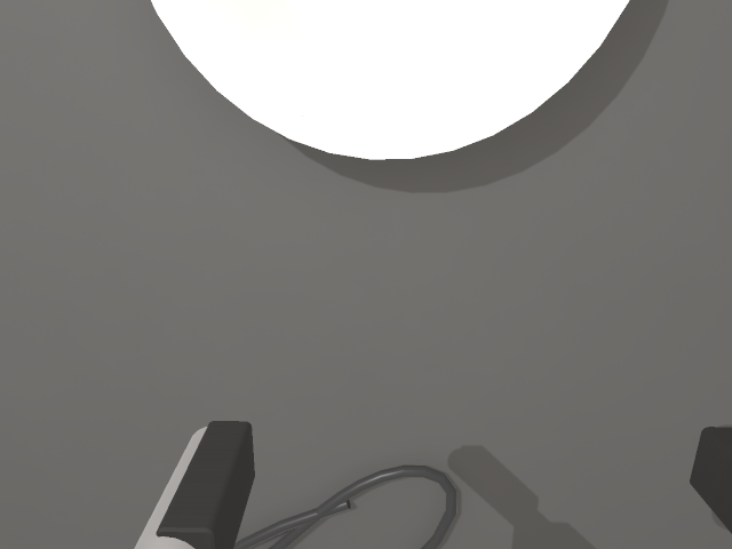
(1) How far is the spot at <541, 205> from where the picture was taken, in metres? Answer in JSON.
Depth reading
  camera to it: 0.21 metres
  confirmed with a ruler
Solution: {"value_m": 0.21}
